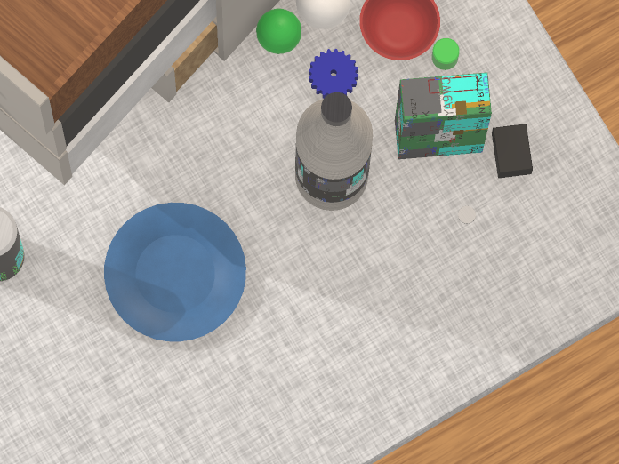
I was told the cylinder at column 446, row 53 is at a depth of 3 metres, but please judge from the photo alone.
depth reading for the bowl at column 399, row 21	4.28 metres
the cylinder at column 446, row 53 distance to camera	4.25 metres
